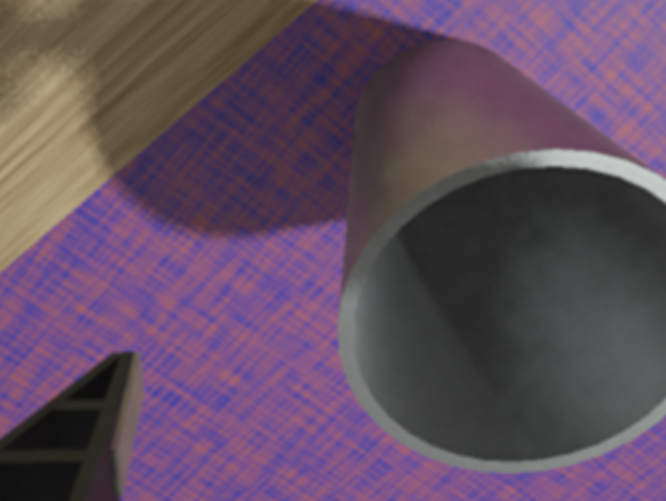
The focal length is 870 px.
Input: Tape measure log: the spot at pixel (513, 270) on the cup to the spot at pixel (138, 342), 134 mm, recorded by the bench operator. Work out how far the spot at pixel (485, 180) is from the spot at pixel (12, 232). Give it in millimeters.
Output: 152 mm.
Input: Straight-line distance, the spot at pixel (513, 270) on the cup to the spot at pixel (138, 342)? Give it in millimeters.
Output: 134 mm.
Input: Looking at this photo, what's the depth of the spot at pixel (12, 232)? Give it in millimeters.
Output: 279 mm.
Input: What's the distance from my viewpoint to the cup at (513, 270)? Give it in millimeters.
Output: 244 mm.
